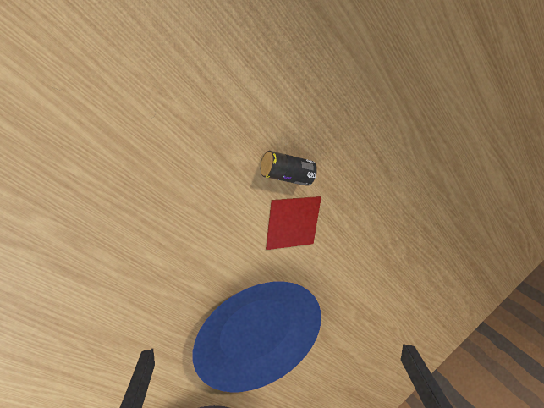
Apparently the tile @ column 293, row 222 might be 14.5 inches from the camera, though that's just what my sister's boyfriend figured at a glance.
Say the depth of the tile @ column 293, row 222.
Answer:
approx. 16.6 inches
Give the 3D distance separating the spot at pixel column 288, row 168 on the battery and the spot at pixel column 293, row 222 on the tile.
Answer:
approx. 3.1 inches
